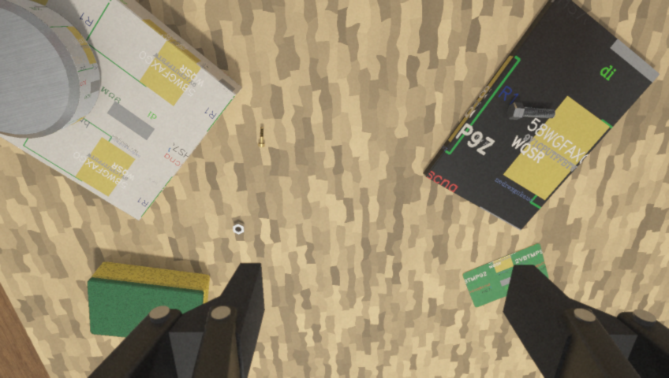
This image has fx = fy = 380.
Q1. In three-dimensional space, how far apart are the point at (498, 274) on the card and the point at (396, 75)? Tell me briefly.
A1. It's about 24.4 cm.

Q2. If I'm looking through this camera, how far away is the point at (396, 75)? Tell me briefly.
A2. Approximately 31.1 cm.

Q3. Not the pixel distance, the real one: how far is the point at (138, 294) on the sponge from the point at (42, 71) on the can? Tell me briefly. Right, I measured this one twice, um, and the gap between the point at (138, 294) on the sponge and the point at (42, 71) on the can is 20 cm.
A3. 20 cm

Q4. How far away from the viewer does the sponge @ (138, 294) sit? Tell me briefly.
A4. 33.6 cm.

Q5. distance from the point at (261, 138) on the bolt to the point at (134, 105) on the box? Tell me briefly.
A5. I get 9.4 cm.

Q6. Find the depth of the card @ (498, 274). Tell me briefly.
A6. The depth is 39.1 cm.

